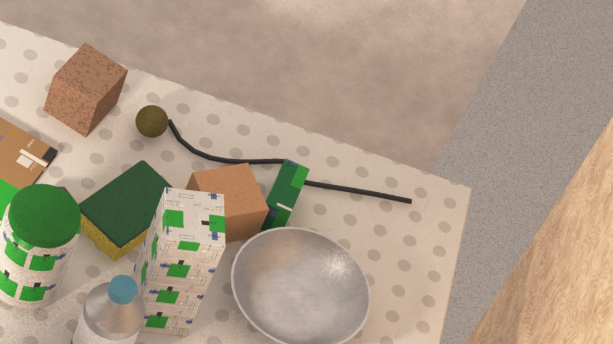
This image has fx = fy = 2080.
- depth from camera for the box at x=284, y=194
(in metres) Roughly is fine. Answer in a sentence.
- I'd estimate 2.5 m.
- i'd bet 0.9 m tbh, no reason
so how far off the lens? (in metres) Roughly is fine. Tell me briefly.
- Somewhere near 2.5 m.
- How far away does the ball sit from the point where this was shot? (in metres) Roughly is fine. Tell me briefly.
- About 2.5 m from the camera.
